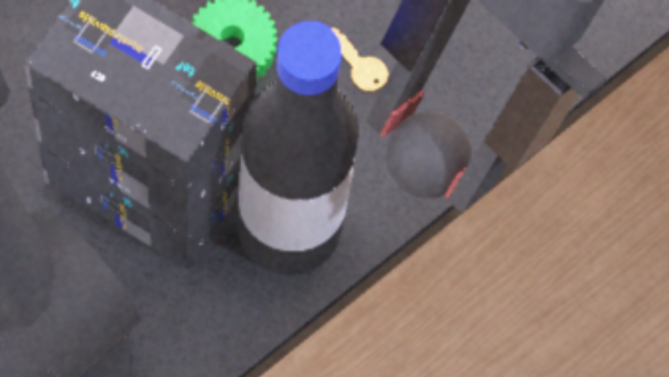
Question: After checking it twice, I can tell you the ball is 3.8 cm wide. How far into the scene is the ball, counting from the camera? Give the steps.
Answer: Real size = 3.8 cm, as given
Edges: (395, 128), (455, 176)
Apparent size = √((455 − 395)² + (176 − 128)²) = 77 px
Focal length ≈ 2170 px
Distance = focal length × real size / apparent size = 2170 × 3.8 / 77 = 107.1 cm
